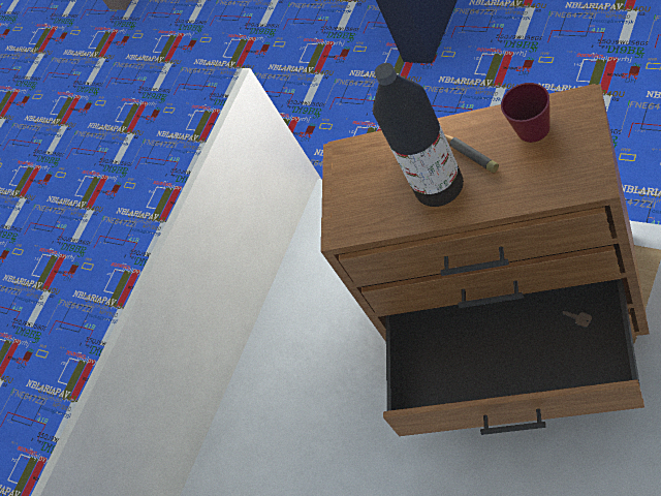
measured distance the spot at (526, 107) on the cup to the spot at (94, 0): 3.2 m
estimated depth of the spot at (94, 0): 4.4 m
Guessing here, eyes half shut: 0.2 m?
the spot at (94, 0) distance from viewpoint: 4.4 m
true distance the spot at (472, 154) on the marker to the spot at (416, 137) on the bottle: 0.2 m
